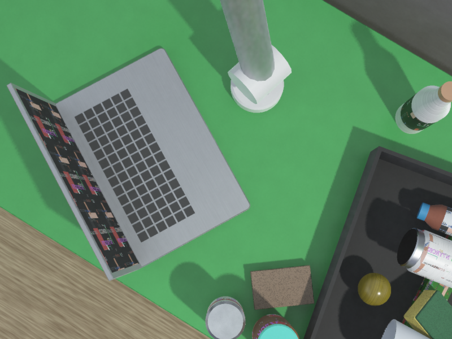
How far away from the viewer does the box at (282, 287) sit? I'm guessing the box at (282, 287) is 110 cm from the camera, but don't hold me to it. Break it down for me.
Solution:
Real size ≈ 6.8 cm
Opposite edges: (280, 268), (284, 306)
Size in the image = √((284 − 280)² + (306 − 268)²) = 38 px
Focal length ≈ 710 px
Depth = focal length × real size ÷ size in the image = 710 × 6.8 ÷ 38 = 127.1 cm
